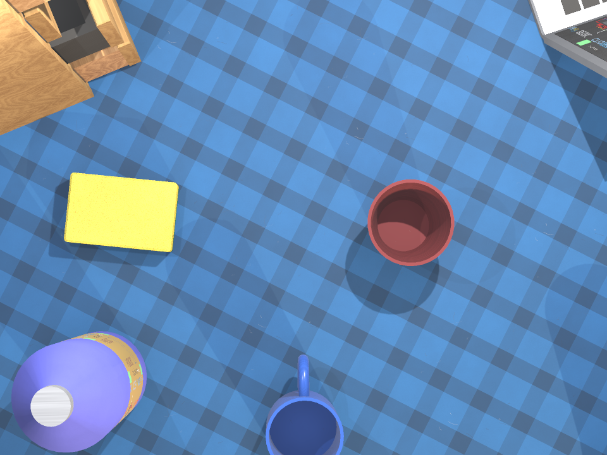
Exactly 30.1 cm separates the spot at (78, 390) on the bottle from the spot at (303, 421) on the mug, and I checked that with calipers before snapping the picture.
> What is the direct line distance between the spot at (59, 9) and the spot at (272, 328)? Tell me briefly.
33 cm
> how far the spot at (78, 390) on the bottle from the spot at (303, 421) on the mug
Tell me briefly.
30.1 cm
